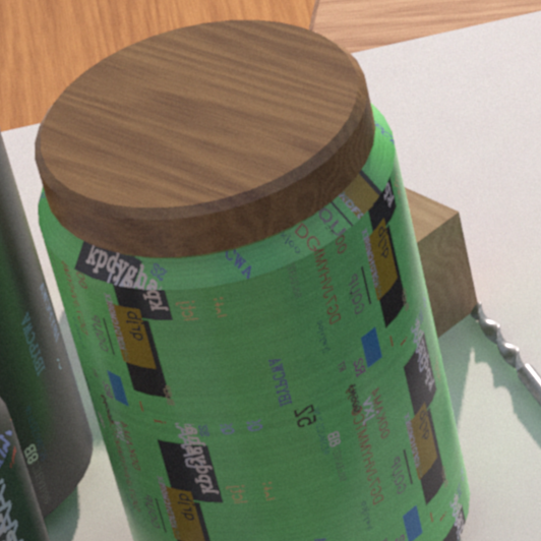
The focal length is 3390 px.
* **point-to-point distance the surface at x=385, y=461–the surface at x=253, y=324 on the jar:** 2.4 in.
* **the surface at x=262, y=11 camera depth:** 132.1 in.
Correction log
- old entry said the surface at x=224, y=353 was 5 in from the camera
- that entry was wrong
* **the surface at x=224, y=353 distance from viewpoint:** 31.8 in.
